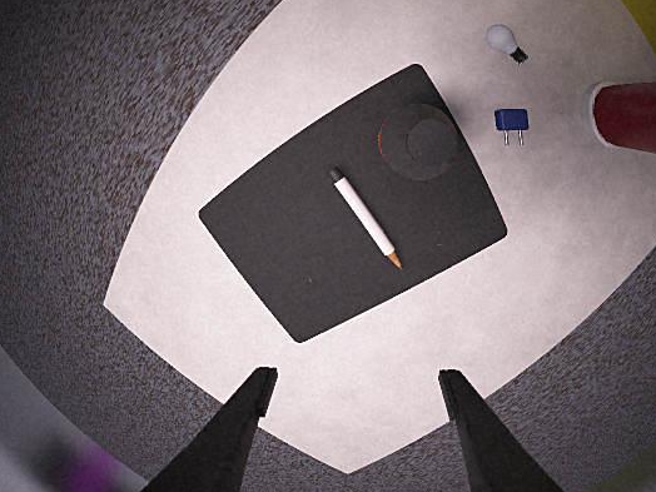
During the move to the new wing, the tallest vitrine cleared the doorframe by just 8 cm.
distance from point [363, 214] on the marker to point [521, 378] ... 180.6 cm
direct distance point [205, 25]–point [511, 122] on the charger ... 141.1 cm
